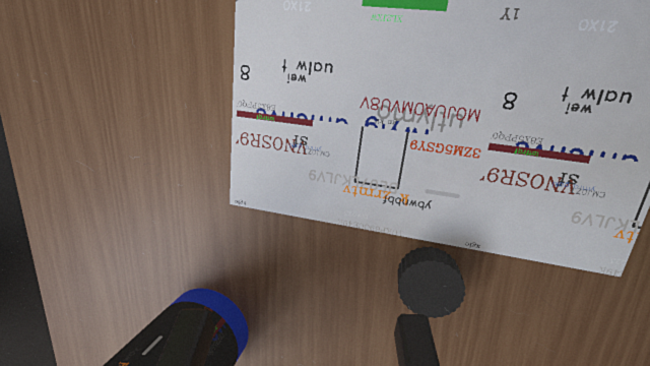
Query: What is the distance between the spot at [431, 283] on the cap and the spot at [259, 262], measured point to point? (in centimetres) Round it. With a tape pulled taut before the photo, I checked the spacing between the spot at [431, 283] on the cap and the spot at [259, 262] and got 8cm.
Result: 8
